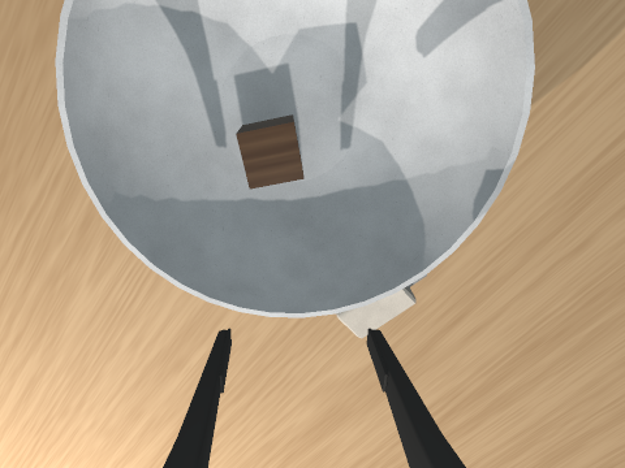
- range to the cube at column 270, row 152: 0.19 m.
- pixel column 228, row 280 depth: 0.21 m.
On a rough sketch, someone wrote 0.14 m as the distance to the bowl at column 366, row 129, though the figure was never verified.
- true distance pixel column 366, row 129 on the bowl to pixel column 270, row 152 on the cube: 0.06 m.
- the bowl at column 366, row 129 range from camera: 0.22 m.
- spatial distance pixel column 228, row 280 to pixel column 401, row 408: 0.11 m.
